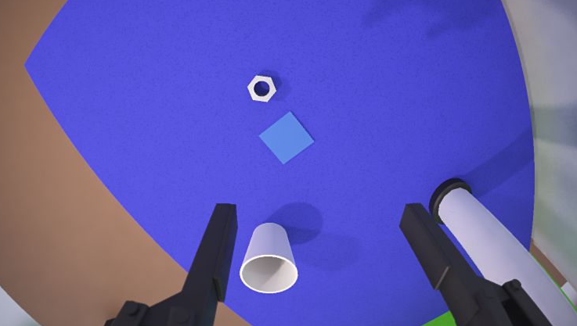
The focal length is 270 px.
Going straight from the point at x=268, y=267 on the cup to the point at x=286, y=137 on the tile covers 0.213 m.
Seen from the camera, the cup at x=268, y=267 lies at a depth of 0.412 m.
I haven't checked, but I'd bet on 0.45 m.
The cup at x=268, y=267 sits 0.412 m from the camera.
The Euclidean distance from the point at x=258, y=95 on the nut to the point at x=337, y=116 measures 0.113 m.
